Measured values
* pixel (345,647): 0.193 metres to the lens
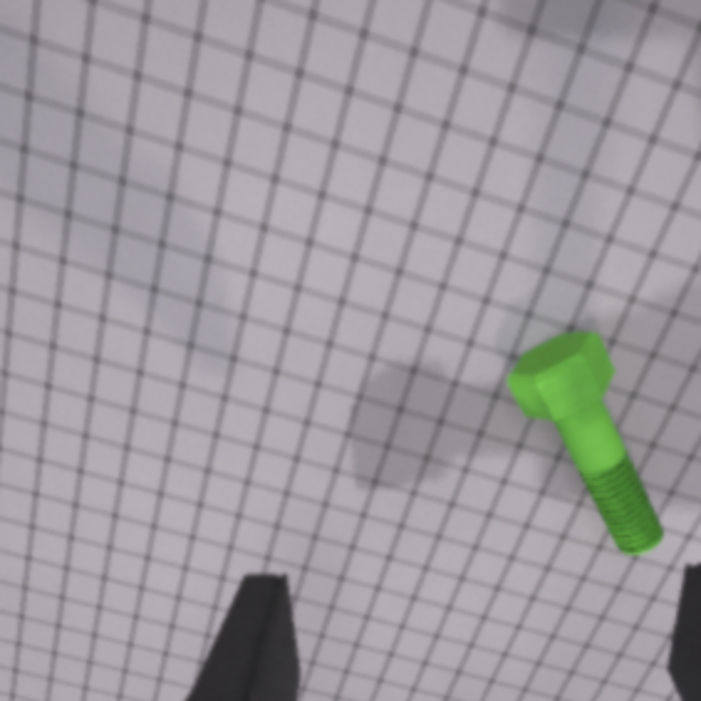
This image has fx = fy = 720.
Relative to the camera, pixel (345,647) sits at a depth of 0.193 metres.
